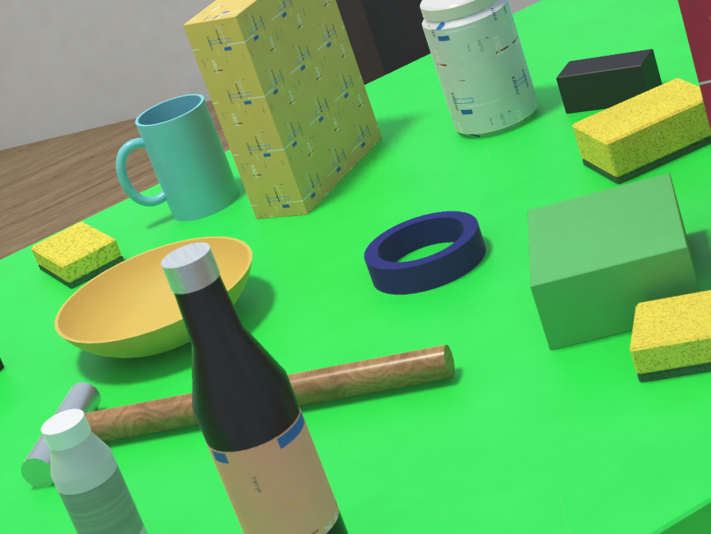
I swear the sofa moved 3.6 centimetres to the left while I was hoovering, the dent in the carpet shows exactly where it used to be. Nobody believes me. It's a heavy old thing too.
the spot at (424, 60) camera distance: 193 centimetres
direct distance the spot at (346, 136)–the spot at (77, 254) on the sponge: 28.8 centimetres
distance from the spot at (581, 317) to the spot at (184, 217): 59.9 centimetres
